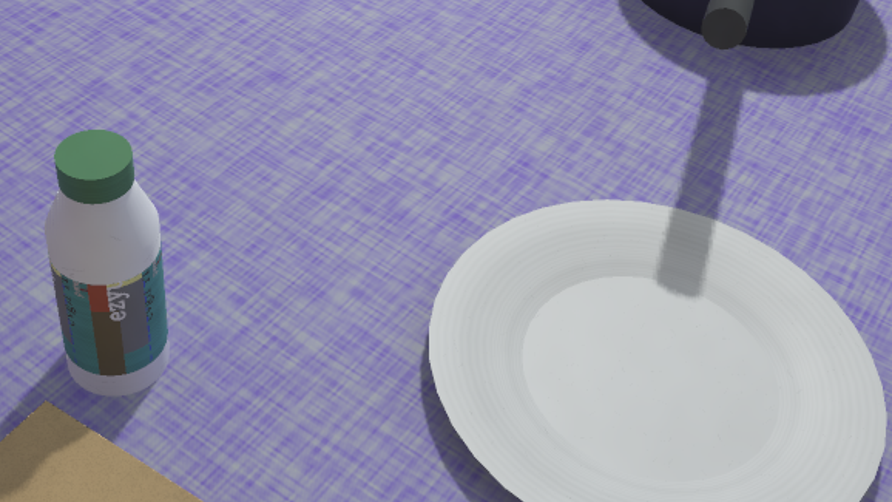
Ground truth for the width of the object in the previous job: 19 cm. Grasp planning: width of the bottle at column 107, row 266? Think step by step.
Depth ≈ 49.2 cm
Endpoints: (52, 268), (161, 256)
Span in the image = √((161 − 52)² + (268 − 256)²) = 110 px
Focal length ≈ 1190 px
Real span = depth × span in the image / focal length = 49.2 × 110 / 1190 = 4.5 cm
